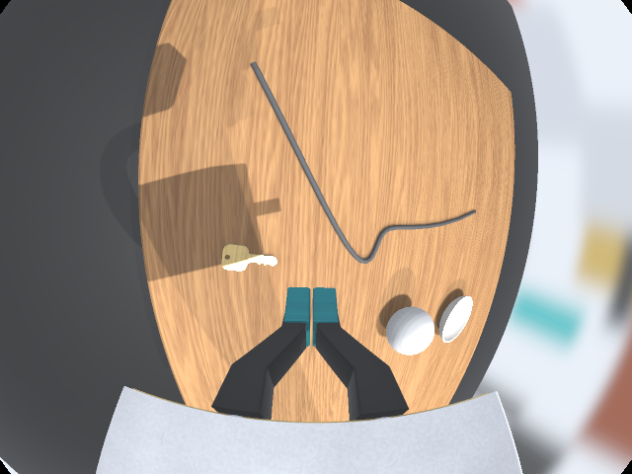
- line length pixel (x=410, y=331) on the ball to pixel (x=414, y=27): 0.356m
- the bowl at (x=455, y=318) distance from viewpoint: 0.341m
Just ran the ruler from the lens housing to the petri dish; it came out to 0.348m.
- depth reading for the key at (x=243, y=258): 0.176m
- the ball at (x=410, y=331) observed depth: 0.223m
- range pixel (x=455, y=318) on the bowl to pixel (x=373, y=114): 0.34m
